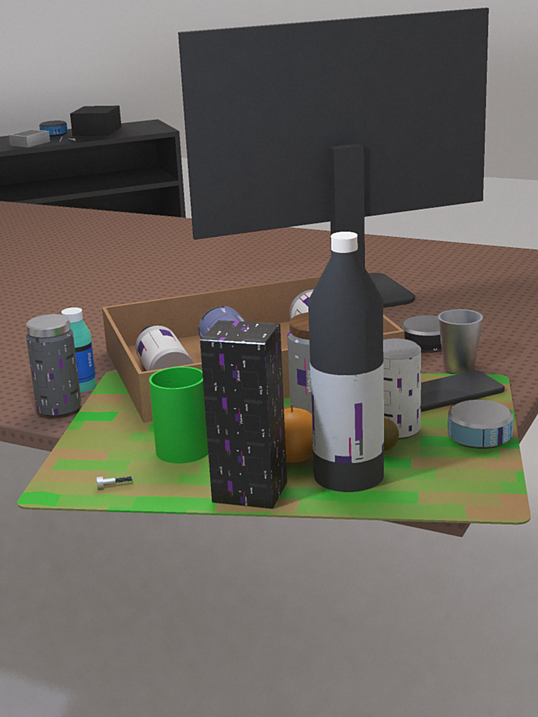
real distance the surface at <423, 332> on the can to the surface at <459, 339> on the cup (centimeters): 11
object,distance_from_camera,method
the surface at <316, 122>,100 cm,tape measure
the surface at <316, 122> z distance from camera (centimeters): 100
